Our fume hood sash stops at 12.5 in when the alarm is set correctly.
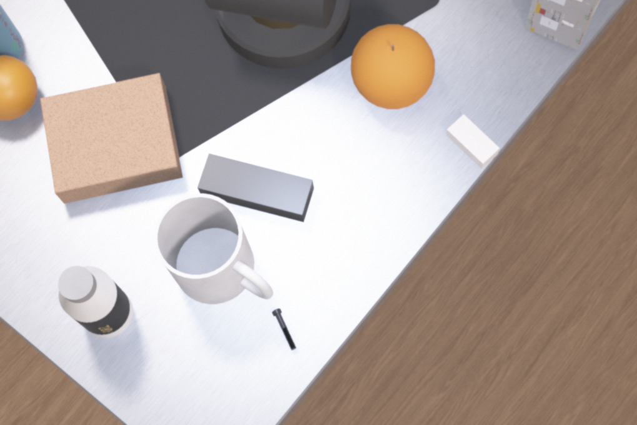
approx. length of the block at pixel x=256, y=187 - 4.3 in
